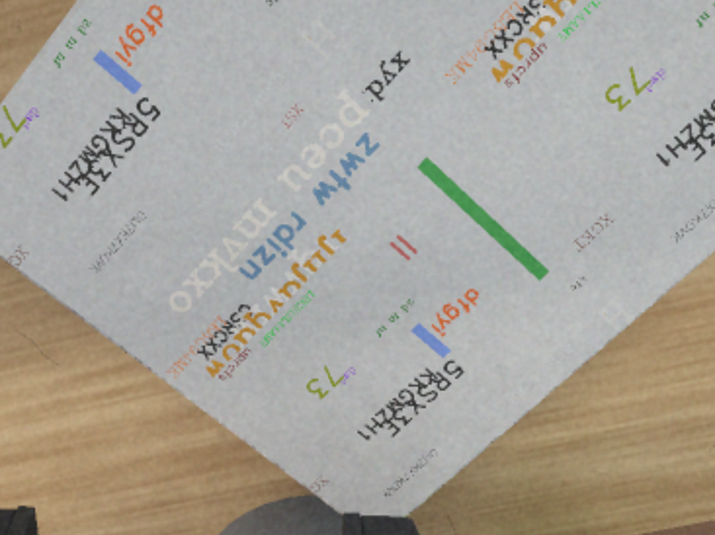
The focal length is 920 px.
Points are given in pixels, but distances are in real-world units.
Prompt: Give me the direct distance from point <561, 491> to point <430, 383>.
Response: Straight line: 5 cm.

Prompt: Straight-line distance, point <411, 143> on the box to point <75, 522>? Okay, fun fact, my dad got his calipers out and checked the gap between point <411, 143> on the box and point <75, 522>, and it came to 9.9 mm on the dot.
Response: I think there's been a mix-up: it looks like 9.9 cm, not 9.9 mm.

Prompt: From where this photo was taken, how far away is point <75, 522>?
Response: It's roughly 16.9 cm from the lens.

